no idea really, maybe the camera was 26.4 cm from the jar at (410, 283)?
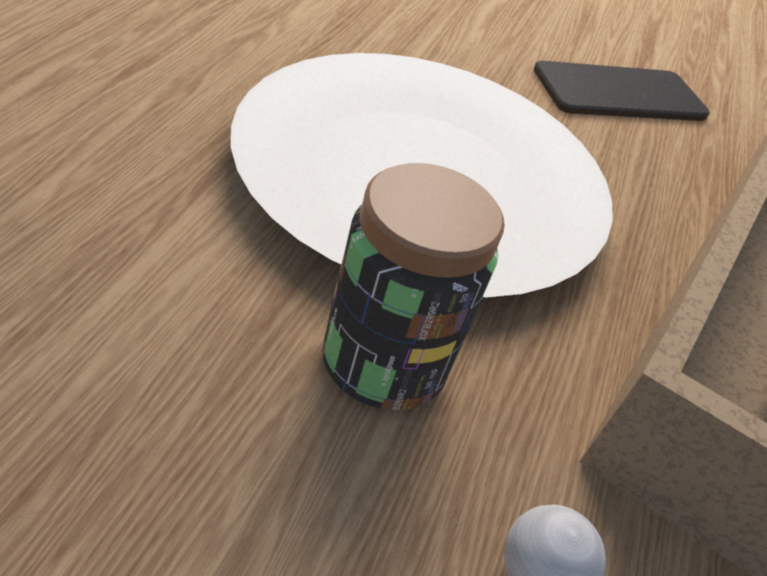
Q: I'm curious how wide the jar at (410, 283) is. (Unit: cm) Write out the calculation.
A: Depth ≈ 34.7 cm
Edge pixels: (342, 257), (473, 314)
Span in the image = √((473 - 342)² + (314 - 257)²) = 143 px
Focal length ≈ 760 px
Actual span = depth · span in the image / focal length = 34.7 · 143 / 760 = 6.5 cm
